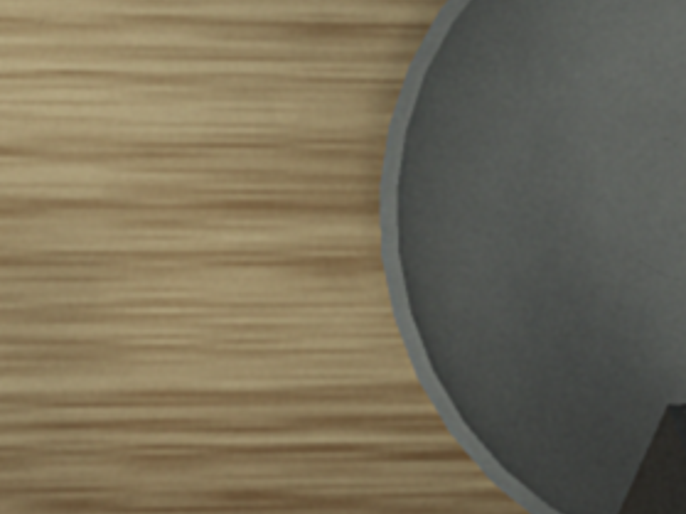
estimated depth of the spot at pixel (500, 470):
22.1 cm.
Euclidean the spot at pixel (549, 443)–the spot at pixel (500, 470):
2.3 cm.
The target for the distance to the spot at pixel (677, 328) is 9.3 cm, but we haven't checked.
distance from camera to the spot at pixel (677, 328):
25.8 cm.
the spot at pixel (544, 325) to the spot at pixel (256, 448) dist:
6 cm.
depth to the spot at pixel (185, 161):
24.1 cm.
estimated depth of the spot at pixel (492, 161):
25 cm.
